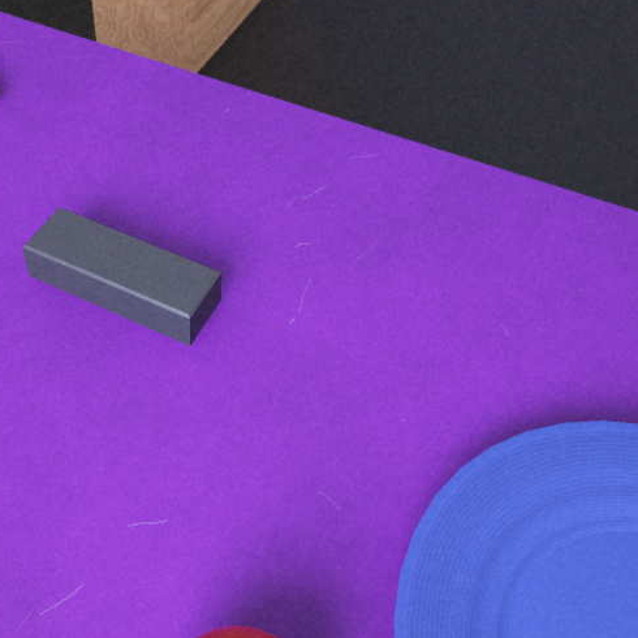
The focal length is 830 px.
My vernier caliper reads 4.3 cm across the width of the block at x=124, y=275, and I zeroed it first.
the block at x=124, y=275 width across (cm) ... 4.3
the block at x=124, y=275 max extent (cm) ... 11
